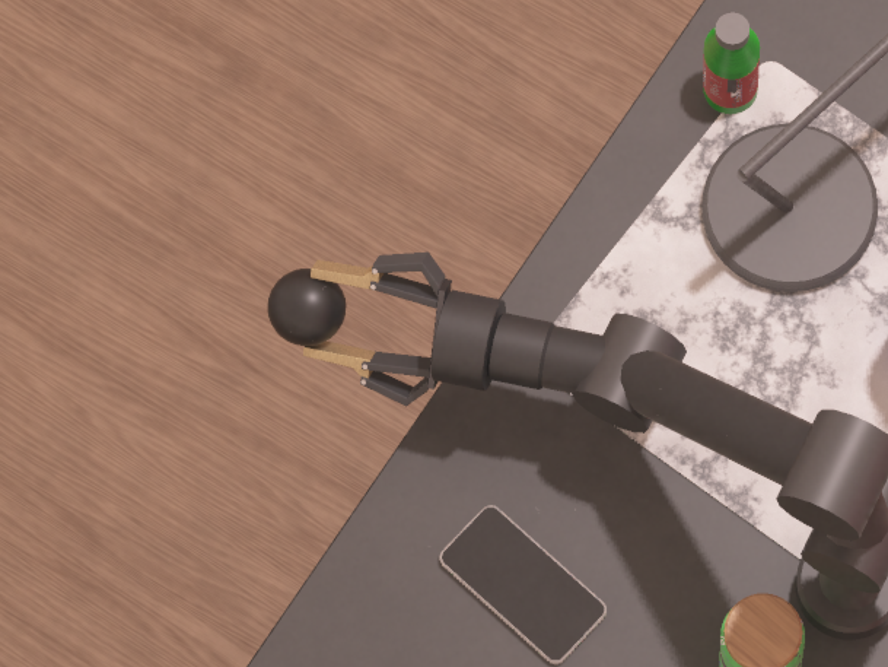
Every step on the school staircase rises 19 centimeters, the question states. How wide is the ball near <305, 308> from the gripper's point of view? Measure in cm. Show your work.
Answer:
Depth ≈ 271.2 cm
Opposite edges: (271, 290), (339, 326)
Span in the image = sqrt((339 - 271)^2 + (326 - 290)^2) = 77 px
Focal length ≈ 3200 px
Real span = depth * span in the image / focal length = 271.2 * 77 / 3200 = 6.5 cm
